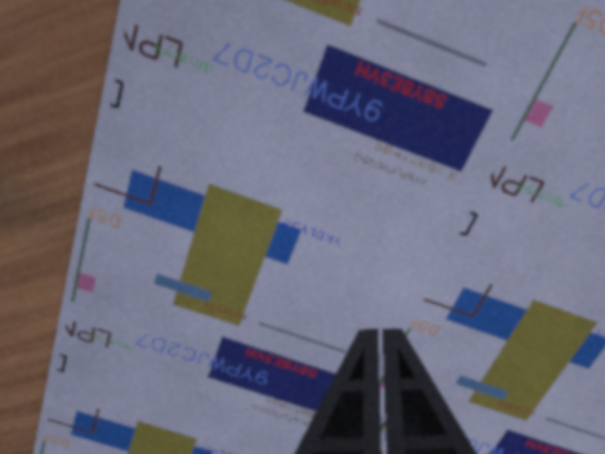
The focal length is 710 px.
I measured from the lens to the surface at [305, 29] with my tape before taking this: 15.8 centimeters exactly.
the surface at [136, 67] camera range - 16.8 centimeters
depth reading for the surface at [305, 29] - 15.8 centimeters
